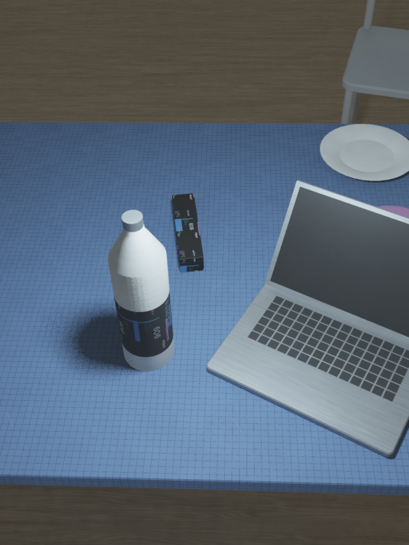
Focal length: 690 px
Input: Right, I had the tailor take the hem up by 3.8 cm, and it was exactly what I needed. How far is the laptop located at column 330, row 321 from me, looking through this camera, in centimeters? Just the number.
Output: 122.3
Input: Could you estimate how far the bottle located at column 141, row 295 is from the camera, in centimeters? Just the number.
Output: 103.3
